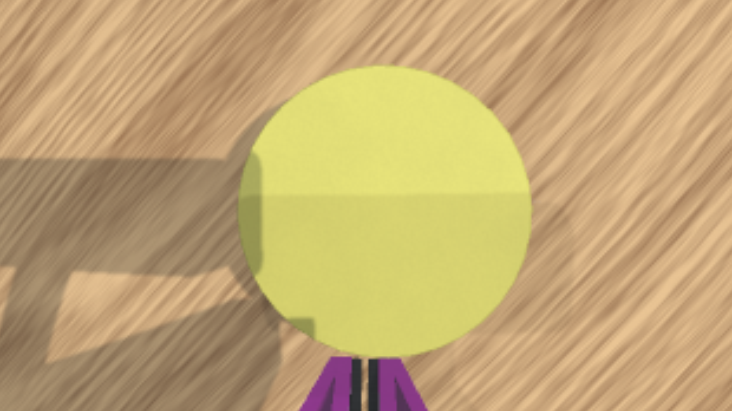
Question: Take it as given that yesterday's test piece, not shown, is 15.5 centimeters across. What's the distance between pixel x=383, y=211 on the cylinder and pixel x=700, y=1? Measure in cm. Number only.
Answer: 10

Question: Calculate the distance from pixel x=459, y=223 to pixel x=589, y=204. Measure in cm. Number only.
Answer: 4.7

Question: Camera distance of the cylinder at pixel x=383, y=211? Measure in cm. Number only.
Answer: 15.6

